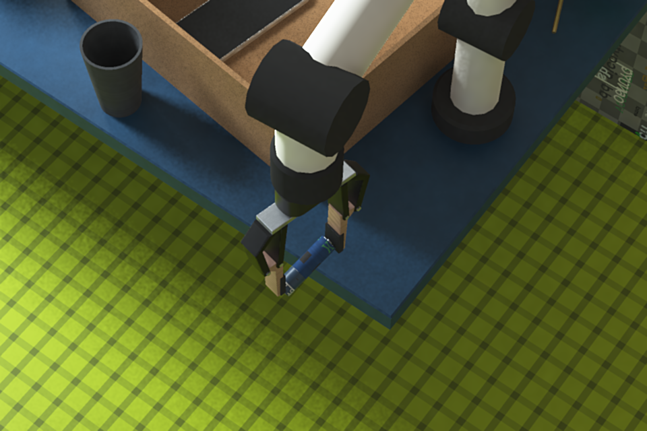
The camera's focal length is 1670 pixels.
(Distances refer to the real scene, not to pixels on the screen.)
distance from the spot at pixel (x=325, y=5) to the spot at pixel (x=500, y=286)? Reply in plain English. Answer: It's about 0.66 metres.
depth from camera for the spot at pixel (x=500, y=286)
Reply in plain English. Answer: The camera is 2.49 metres from the spot at pixel (x=500, y=286).
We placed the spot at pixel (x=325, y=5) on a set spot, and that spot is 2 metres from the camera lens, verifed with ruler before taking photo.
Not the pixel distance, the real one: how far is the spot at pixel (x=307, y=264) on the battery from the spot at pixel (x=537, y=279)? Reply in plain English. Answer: 0.95 metres
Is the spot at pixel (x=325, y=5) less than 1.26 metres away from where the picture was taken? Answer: no
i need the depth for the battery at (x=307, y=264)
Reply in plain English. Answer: It's 1.61 metres away.
